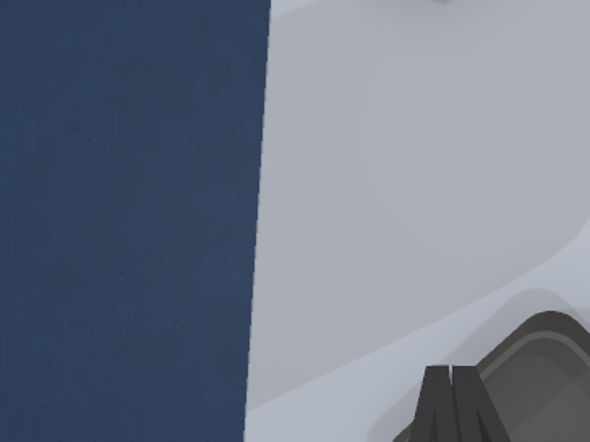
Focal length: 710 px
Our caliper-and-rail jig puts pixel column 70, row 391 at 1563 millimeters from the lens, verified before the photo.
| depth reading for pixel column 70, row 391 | 1563 millimeters. |
